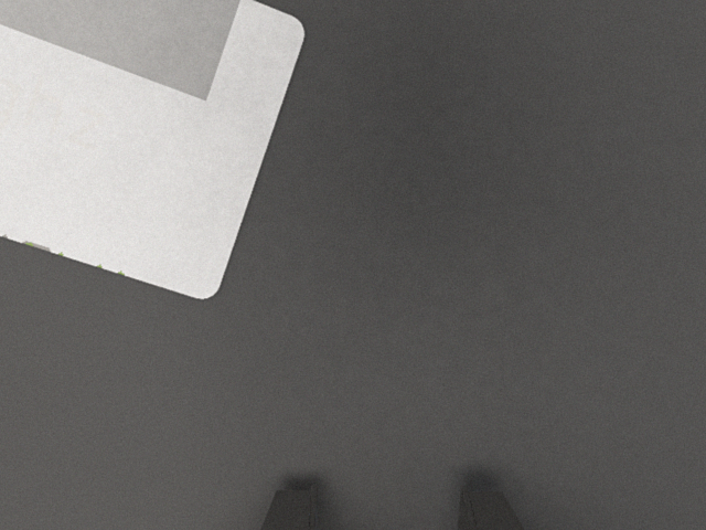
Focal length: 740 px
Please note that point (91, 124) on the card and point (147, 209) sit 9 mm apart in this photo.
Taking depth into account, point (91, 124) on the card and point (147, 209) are 9 mm apart.
